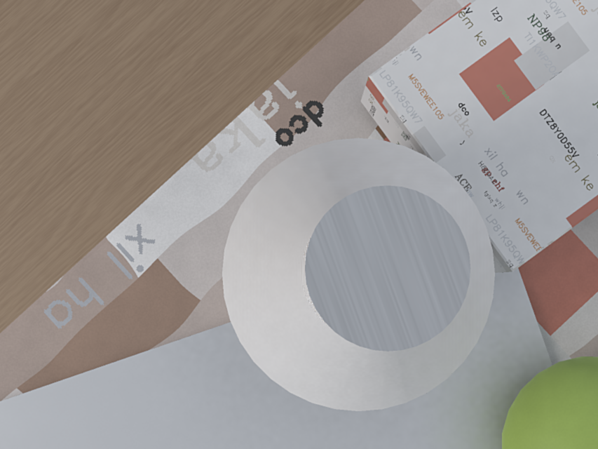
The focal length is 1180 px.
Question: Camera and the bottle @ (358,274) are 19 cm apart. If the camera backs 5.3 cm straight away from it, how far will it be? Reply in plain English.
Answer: It works out to 24.3 cm.

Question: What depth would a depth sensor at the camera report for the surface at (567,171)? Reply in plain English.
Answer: The surface at (567,171) is at a depth of 40.3 cm.

